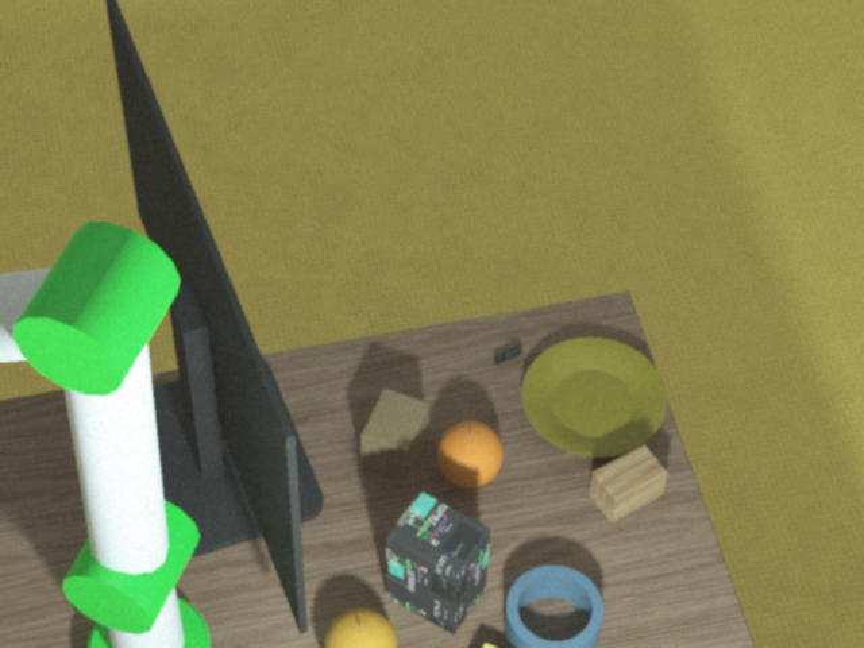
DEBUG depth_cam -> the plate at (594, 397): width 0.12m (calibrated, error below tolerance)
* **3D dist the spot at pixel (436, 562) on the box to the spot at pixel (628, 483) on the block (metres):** 0.2
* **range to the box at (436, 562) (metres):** 1.53
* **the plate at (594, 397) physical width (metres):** 0.12
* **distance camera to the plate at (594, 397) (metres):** 1.73
